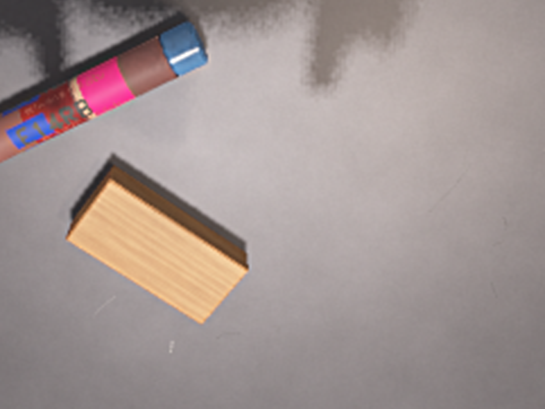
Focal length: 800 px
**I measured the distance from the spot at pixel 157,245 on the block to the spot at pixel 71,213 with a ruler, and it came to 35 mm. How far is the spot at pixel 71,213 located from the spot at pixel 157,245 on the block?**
35 mm

